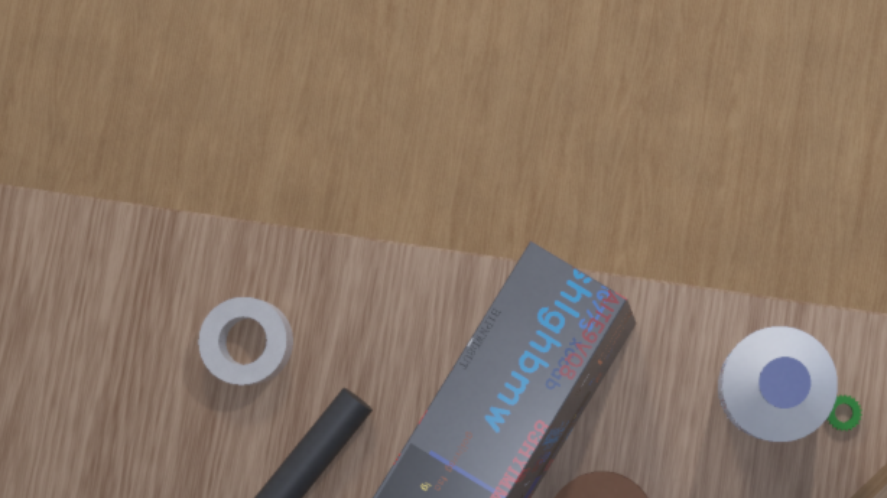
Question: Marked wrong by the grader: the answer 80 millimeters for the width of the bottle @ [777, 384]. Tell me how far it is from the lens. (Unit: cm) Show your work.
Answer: Actual span: about 7.1 cm
Endpoints: (718, 383), (837, 383)
Span in pixels = 837 - 718 = 119 px
Focal length: about 1610 px
Depth = focal length * actual span / span in pixels = 1610 * 7.1 / 119 = 96.1 cm
